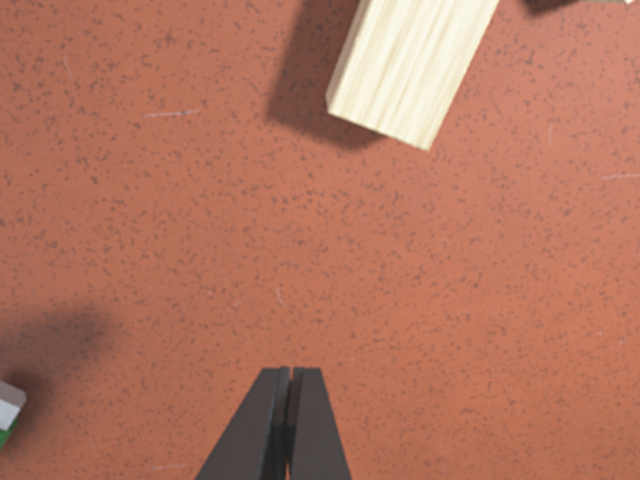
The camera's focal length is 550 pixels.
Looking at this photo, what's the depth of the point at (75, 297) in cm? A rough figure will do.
22 centimeters
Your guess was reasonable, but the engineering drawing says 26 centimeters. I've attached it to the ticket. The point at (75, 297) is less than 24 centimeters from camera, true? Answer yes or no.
no
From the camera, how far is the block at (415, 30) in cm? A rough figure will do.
18 centimeters
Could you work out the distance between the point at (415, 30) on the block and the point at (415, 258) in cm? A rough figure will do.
11 centimeters
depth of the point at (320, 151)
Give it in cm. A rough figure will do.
23 centimeters
